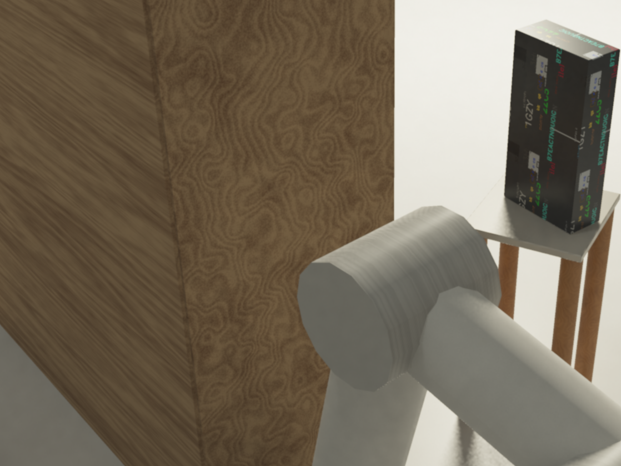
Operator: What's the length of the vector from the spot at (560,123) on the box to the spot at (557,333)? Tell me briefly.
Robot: From the spot at (560,123) on the box to the spot at (557,333) it is 20.7 centimetres.
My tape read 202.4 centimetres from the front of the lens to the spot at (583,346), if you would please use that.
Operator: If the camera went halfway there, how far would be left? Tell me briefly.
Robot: That would be 101.2 centimetres.
